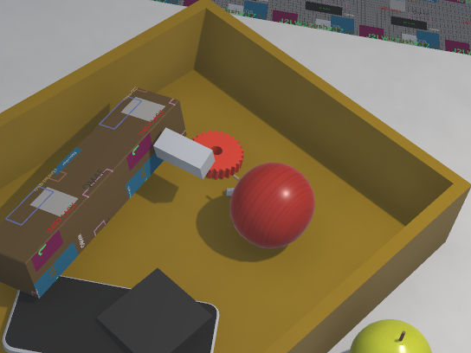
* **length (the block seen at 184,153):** 5 centimetres
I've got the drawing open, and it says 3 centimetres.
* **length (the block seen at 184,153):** 3 centimetres
